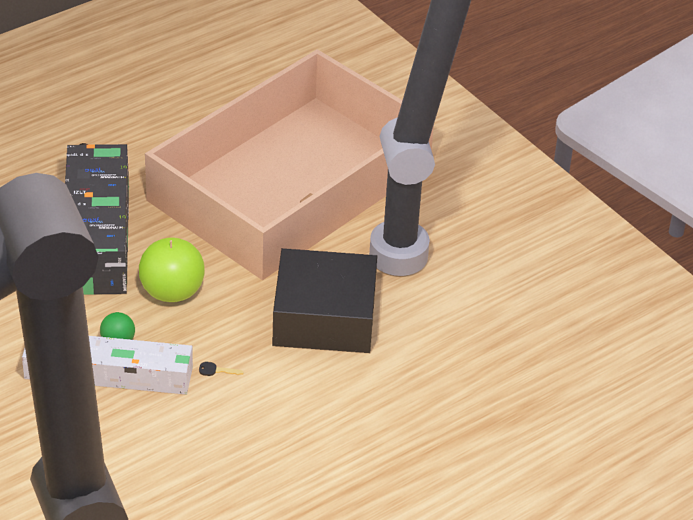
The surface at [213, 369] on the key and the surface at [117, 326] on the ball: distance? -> 0.12 m
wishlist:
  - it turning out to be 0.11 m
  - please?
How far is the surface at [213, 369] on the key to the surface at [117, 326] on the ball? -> 0.12 m
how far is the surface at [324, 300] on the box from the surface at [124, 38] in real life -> 0.62 m
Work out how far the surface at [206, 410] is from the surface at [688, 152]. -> 1.26 m
